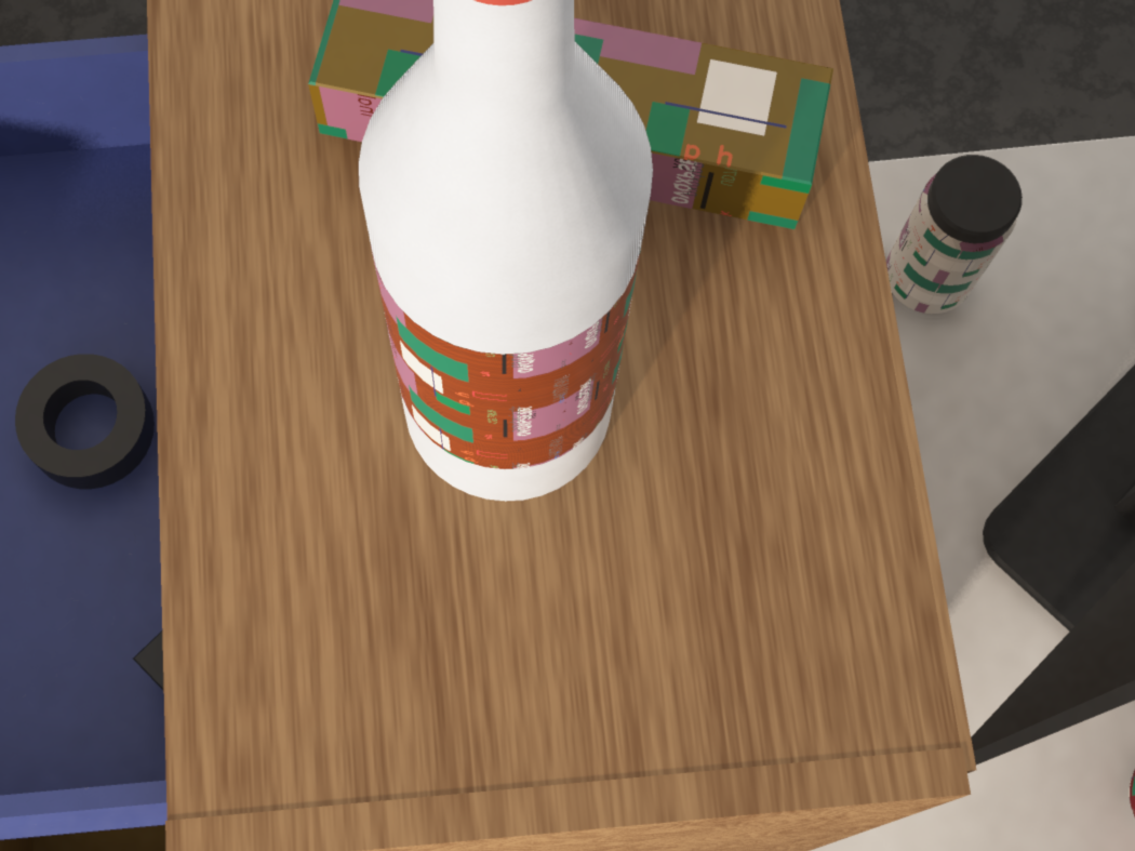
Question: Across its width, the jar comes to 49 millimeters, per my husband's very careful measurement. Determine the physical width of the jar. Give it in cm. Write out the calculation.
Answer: Actual size = 4.9 cm (from the question)
No estimate is needed, so the answer is 4.9 cm.
